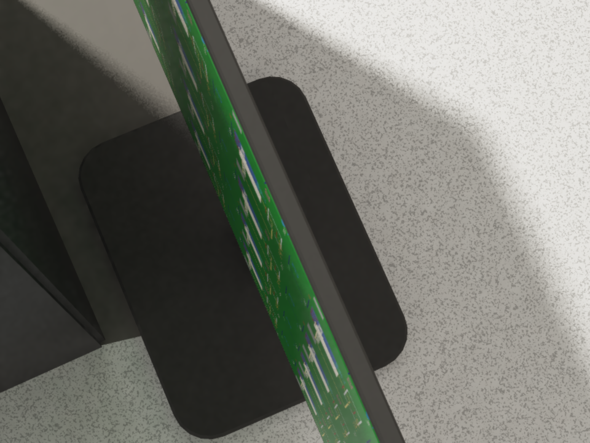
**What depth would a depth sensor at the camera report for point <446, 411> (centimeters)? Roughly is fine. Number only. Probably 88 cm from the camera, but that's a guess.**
94

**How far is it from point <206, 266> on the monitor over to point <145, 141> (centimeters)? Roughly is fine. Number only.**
10

